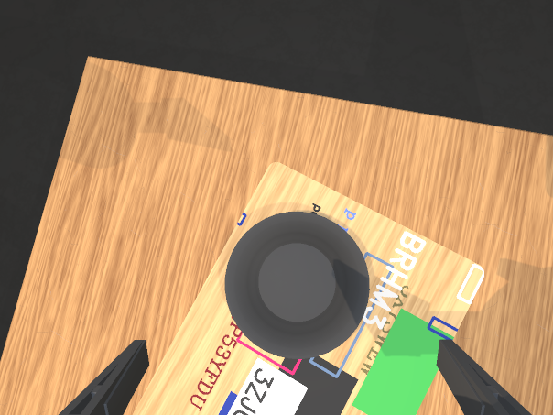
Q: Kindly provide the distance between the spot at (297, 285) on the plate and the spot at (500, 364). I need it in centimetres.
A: About 21.1 cm.
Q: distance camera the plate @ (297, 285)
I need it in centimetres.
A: About 36.2 cm.
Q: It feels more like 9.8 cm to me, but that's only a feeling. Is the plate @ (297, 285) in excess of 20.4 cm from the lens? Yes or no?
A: Yes.
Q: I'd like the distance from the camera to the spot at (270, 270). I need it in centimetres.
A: About 36.6 cm.
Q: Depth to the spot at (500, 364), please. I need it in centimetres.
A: About 33.7 cm.
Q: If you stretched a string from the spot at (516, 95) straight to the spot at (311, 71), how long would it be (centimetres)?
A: About 61.2 cm.
